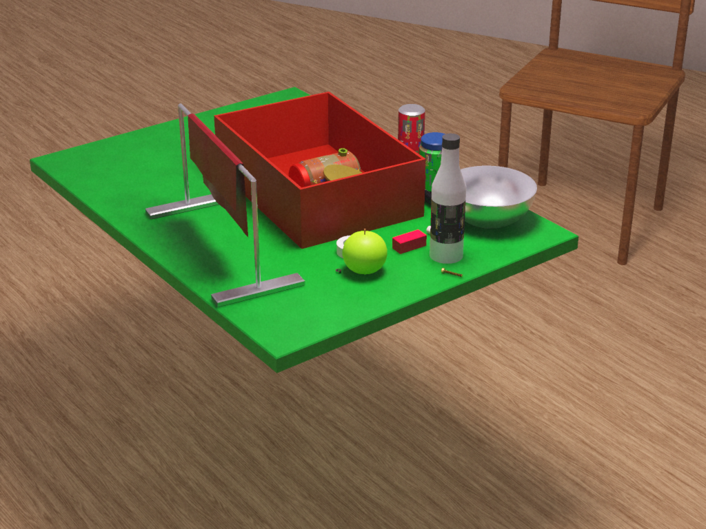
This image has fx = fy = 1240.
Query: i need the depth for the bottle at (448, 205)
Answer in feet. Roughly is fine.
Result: 7 ft
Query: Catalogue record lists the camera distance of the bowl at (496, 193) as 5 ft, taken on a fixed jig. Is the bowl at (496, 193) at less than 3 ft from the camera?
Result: no
